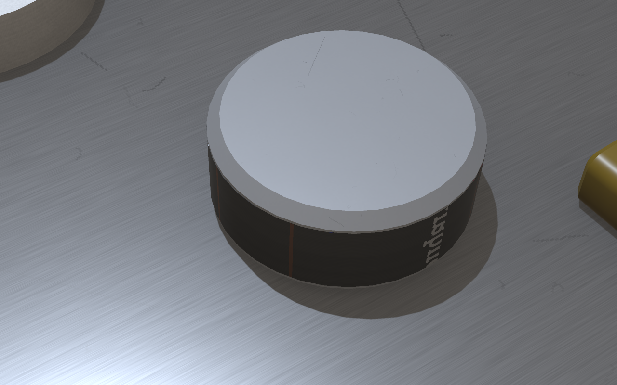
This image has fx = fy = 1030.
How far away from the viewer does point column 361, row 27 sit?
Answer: 390 millimetres
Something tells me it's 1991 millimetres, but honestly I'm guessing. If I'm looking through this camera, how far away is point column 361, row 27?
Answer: 390 millimetres
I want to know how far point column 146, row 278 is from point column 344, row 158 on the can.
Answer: 71 millimetres
